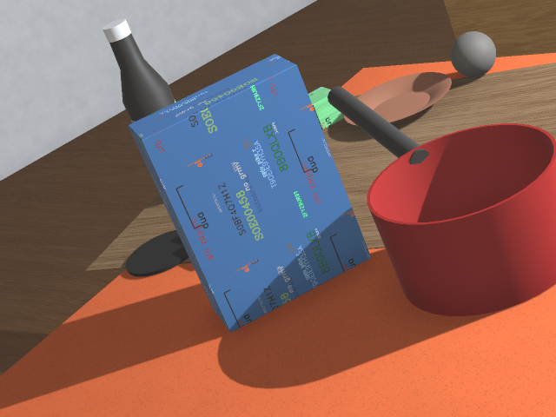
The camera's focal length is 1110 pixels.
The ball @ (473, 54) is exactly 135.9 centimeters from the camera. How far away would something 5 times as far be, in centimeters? Going by the figure you gave, it's 679.5 centimeters.
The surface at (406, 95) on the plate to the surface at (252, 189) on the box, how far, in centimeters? 45.2 centimeters
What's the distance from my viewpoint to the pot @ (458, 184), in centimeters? 105.8 centimeters.
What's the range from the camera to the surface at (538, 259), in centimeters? 91.7 centimeters.
